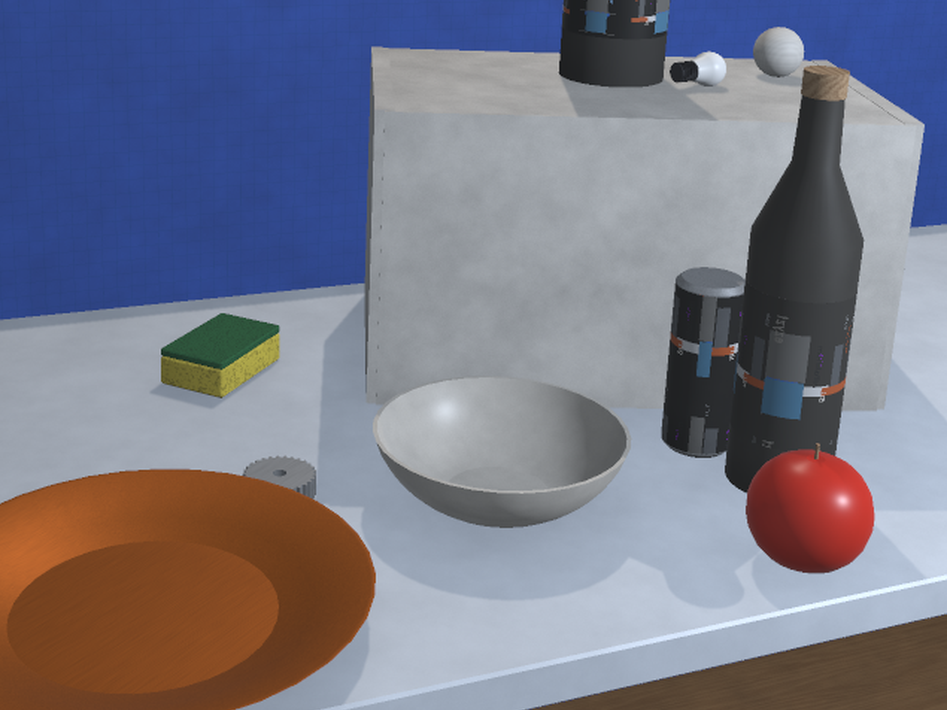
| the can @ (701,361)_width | 4.7 centimetres |
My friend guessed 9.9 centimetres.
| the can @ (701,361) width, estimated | 4.7 centimetres |
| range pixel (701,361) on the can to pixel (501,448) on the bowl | 15.8 centimetres |
